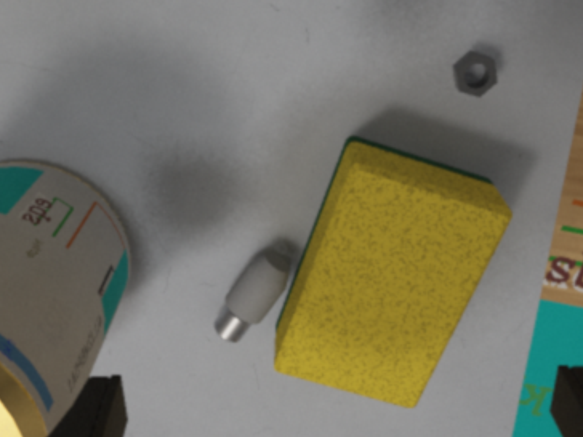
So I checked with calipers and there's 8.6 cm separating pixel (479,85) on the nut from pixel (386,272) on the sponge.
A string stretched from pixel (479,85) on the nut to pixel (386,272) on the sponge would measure 8.6 cm.
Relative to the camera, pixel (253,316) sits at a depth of 32.8 cm.
